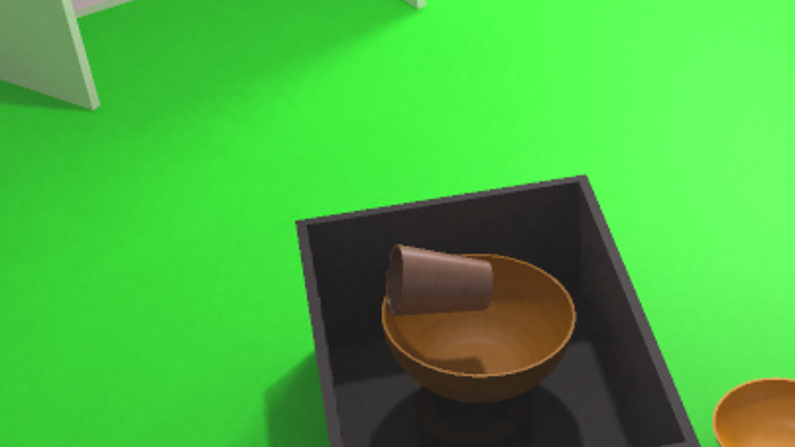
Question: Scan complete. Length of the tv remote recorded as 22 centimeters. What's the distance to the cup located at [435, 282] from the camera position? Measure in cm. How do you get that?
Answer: Real size ≈ 10.6 cm
Edges: (386, 280), (490, 280)
Apparent size = 490 - 386 = 104 px
Focal length ≈ 1450 px
Distance = focal length × real size / apparent size = 1450 × 10.6 / 104 = 147.8 cm
